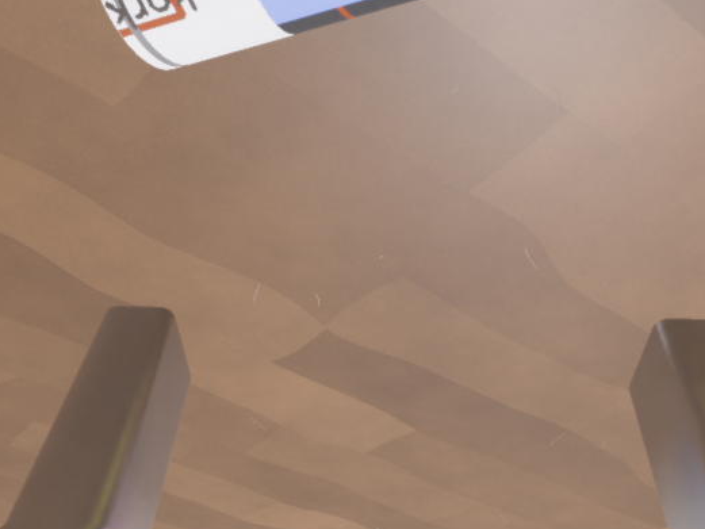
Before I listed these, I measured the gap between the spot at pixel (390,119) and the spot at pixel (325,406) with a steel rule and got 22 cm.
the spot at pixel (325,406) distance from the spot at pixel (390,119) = 22 cm
